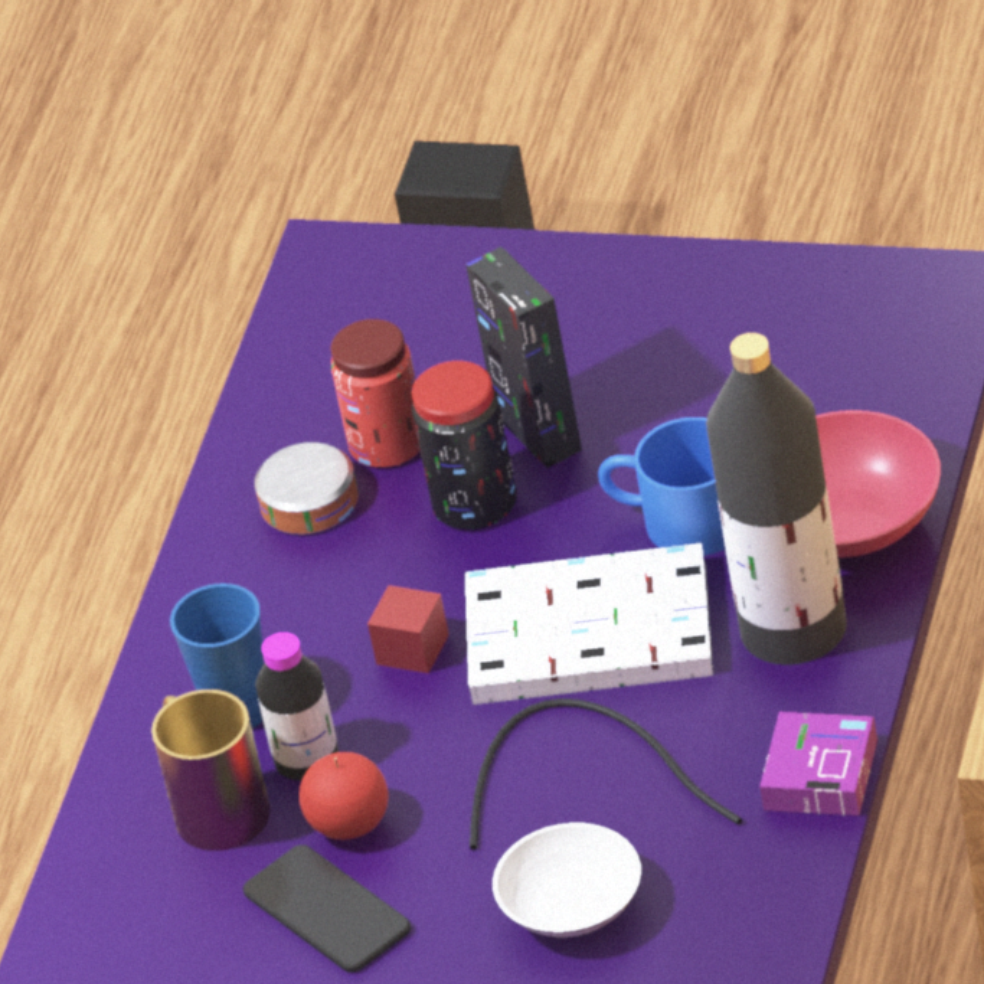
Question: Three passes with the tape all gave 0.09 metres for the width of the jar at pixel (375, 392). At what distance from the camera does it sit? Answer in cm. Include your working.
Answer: Physical span = 9.0 cm, as given
Endpoints: (338, 401), (413, 385)
Span in the image = √((413 − 338)² + (401 − 385)²) = 77 px
Focal length ≈ 6490 px
Depth = focal length × physical span ÷ span in the image = 6490 × 9.0 ÷ 77 = 758.6 cm
